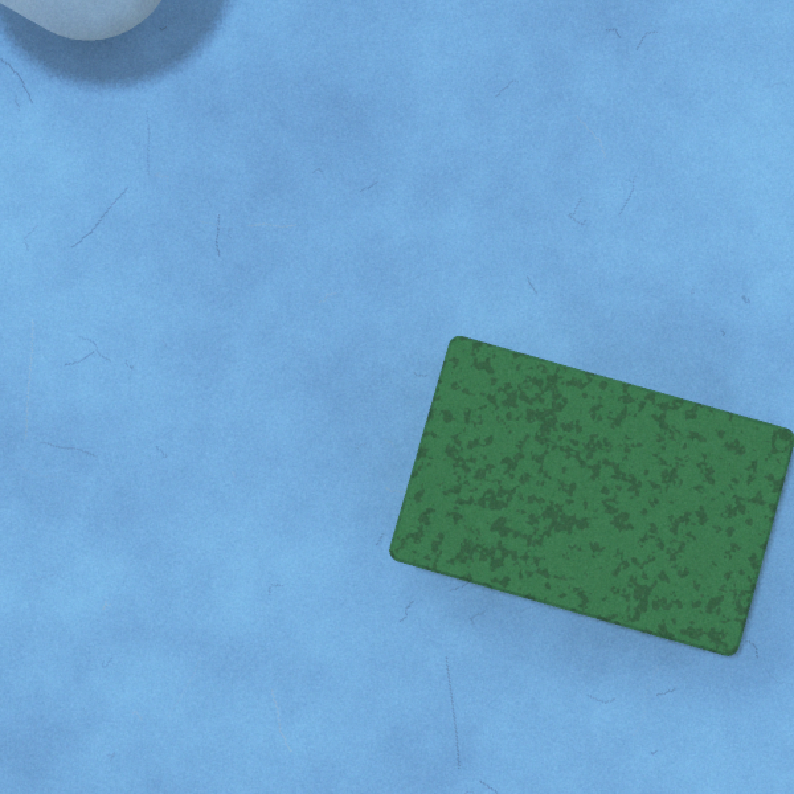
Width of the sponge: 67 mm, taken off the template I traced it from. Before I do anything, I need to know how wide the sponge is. 67 mm
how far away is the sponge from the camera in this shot 387 mm
